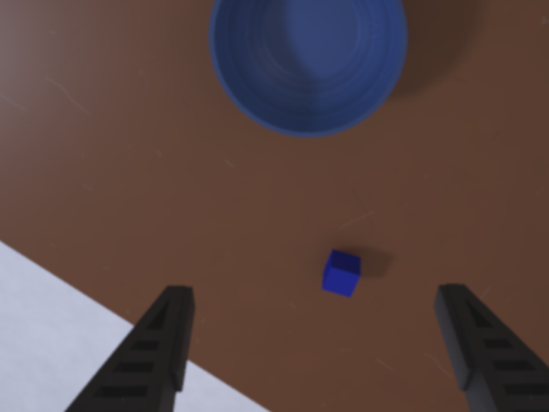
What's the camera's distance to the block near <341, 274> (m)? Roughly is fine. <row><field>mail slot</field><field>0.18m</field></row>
0.36m
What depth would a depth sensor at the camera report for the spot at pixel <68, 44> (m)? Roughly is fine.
0.32m
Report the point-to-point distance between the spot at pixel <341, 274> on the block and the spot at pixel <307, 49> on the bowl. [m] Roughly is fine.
0.15m
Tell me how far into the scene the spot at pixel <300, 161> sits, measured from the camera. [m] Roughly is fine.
0.34m
